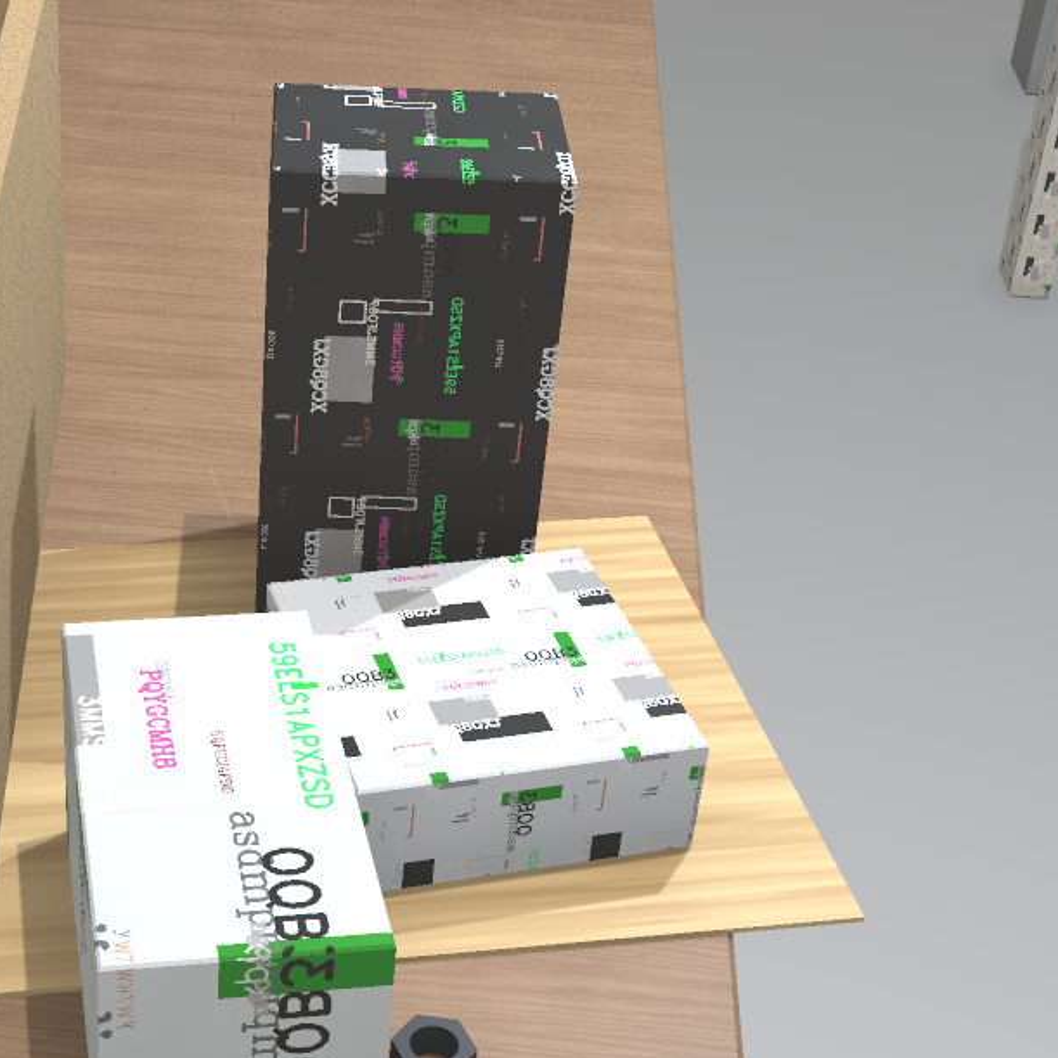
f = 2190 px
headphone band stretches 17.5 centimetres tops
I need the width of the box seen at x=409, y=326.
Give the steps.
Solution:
Depth: about 66.7 cm
Edge pixels: (264, 347), (556, 357)
Size in pixels = sqrt((556 - 264)^2 + (357 - 347)^2) = 292 px
Actual size = depth * size in pixels / focal length = 66.7 * 292 / 2190 = 8.9 cm
